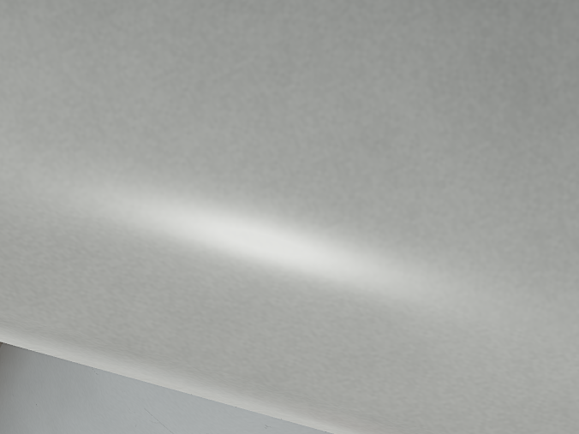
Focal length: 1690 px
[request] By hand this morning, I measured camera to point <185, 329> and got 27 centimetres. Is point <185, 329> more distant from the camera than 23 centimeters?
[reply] yes
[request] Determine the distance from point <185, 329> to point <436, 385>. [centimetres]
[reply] approx. 4.1 centimeters
